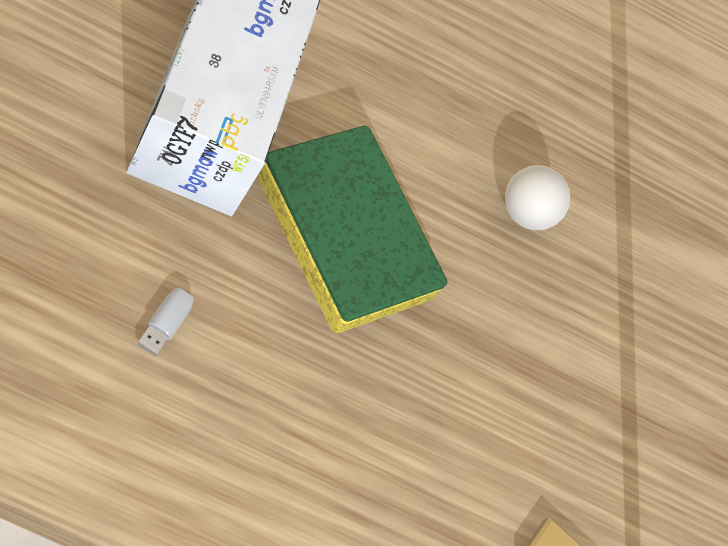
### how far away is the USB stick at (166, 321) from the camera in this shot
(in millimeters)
~781 mm

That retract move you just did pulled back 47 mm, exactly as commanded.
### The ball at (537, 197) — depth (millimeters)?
~872 mm

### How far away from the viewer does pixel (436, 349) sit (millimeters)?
~846 mm

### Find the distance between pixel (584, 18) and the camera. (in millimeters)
~996 mm

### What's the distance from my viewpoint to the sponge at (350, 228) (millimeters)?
~829 mm

